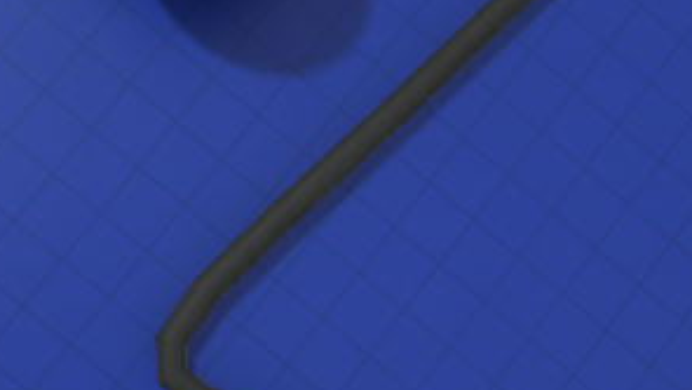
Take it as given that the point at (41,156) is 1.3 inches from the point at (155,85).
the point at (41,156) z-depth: 10.3 inches
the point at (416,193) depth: 11.1 inches
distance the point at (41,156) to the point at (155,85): 1.3 inches
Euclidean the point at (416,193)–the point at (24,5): 4.2 inches
